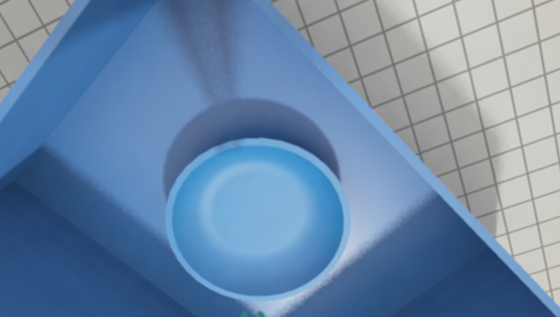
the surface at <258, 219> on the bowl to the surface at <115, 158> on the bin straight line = 7.5 centimeters
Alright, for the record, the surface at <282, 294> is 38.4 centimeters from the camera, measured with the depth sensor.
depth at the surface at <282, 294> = 38.4 centimeters
